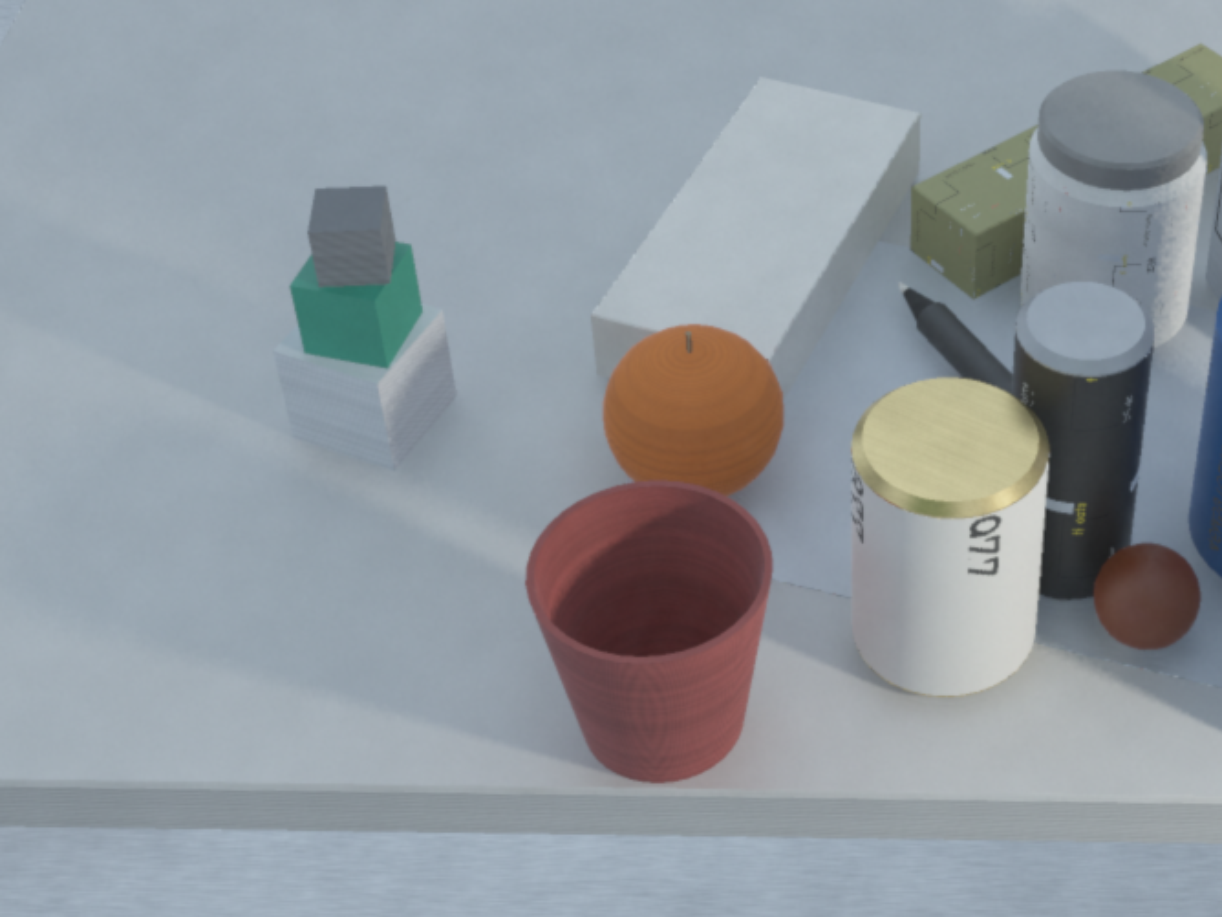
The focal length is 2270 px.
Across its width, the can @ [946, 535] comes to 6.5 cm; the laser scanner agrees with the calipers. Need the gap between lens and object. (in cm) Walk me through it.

Physical size = 6.5 cm, as given
Edge pixels: (851, 537), (1041, 537)
Apparent size = 1041 - 851 = 190 px
Distance from the camera = focal length * physical size / apparent size = 2270 * 6.5 / 190 = 77.7 cm
